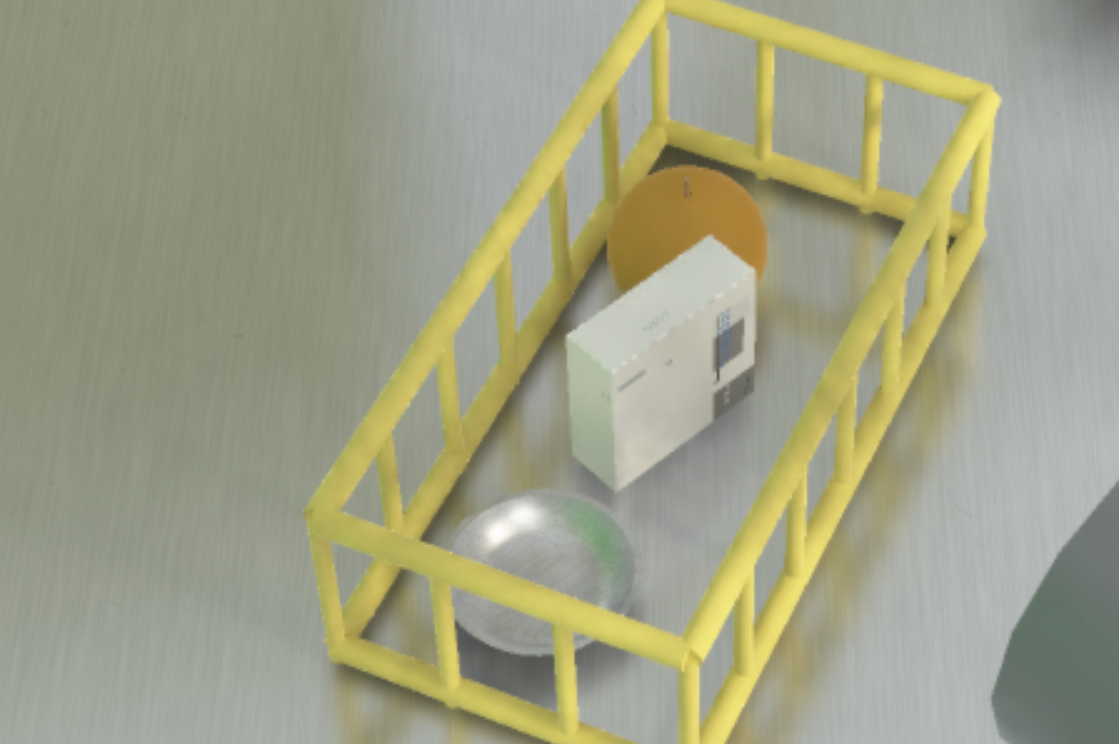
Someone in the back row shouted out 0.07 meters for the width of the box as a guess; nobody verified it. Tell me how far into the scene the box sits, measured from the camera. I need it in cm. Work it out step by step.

Real span ≈ 9.2 cm
Endpoints: (572, 427), (756, 293)
Span in pixels = √((756 - 572)² + (427 - 293)²) = 228 px
Focal length ≈ 3070 px
Distance = focal length × real span / span in pixels = 3070 × 9.2 / 228 = 123.9 cm
